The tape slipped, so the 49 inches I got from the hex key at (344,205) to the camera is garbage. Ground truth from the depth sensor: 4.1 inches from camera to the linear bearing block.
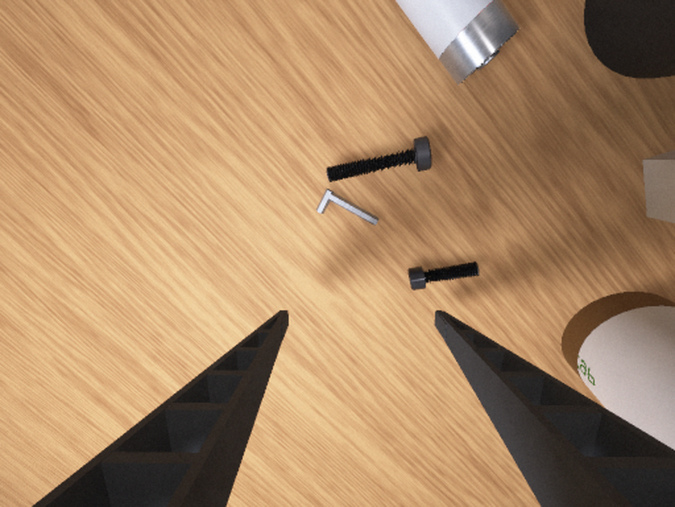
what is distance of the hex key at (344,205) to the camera 5.9 inches.
